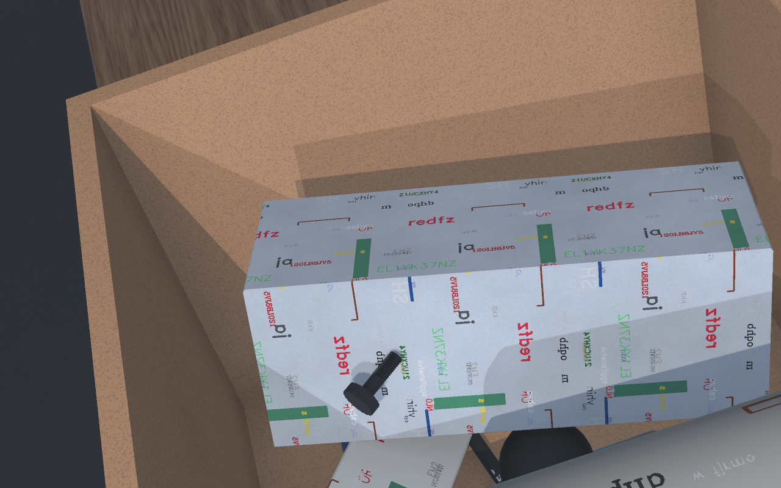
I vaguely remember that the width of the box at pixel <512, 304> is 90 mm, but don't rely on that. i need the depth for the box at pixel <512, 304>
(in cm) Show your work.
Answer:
True size ≈ 10.4 cm
Edges: (500, 181), (521, 429)
Size in pixels = sqrt((521 - 500)^2 + (429 - 181)^2) = 249 px
Focal length ≈ 1390 px
Distance = focal length * true size / size in pixels = 1390 * 10.4 / 249 = 58.1 cm
